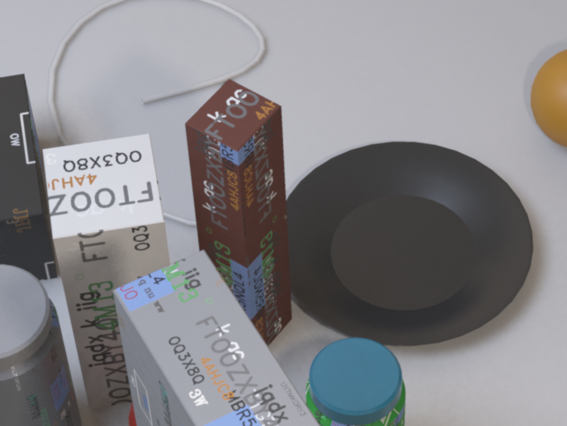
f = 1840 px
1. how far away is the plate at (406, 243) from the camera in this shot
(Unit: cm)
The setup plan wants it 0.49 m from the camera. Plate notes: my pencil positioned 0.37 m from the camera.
129.1 centimeters.
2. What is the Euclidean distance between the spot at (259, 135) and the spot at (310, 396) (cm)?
16.3 centimeters.
